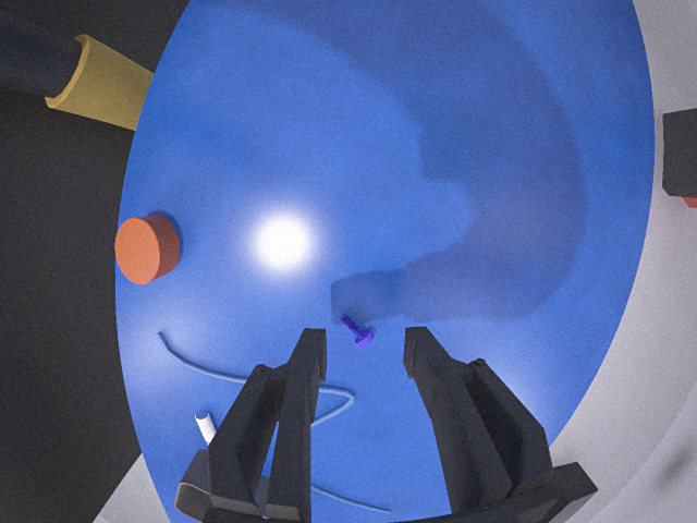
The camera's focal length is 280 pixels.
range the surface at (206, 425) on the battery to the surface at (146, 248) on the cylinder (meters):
0.172
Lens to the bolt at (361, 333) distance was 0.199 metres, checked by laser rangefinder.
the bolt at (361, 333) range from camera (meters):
0.199
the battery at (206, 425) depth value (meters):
0.217
